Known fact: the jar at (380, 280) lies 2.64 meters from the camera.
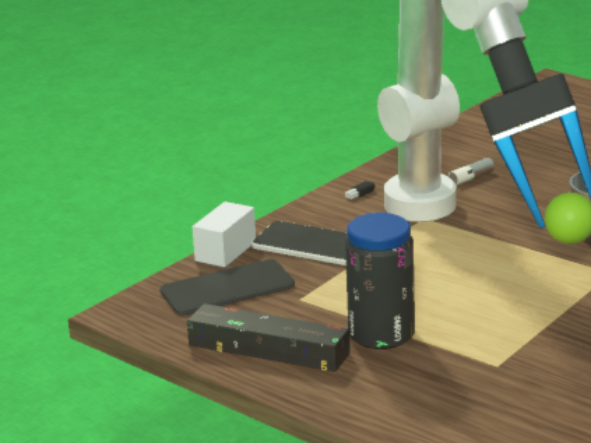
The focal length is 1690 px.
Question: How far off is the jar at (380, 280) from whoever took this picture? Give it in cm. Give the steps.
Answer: Distance from the camera ≈ 264.0 cm (from the question)
No estimate is needed, so the answer is 264.0 cm.
